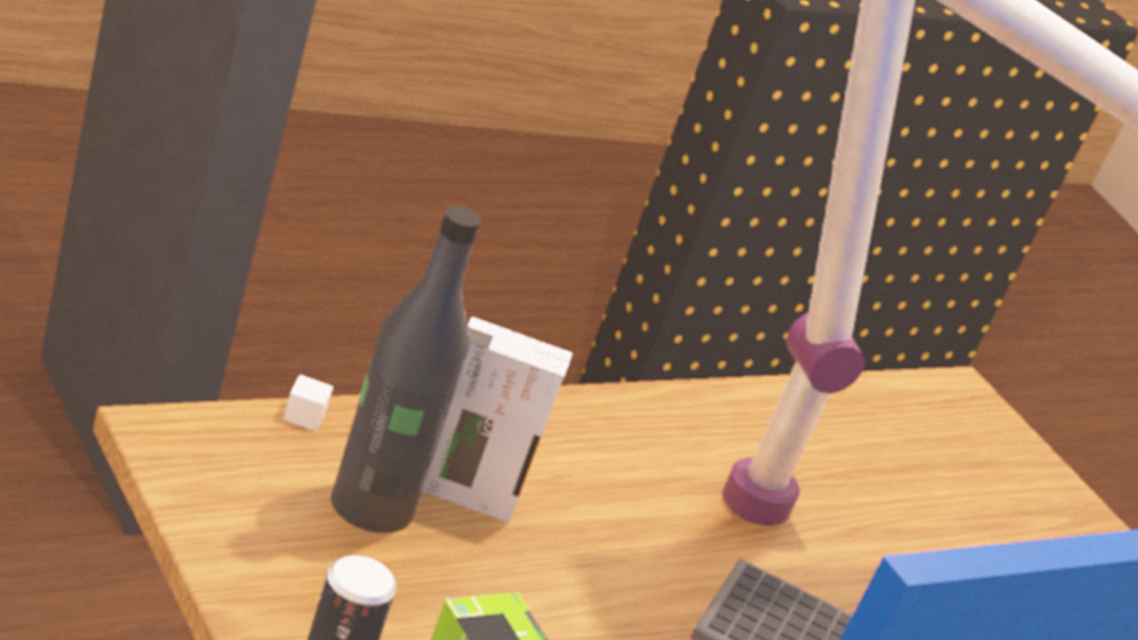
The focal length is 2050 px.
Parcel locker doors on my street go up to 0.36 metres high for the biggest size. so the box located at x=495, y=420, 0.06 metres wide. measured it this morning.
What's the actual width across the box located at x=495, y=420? 0.06 metres
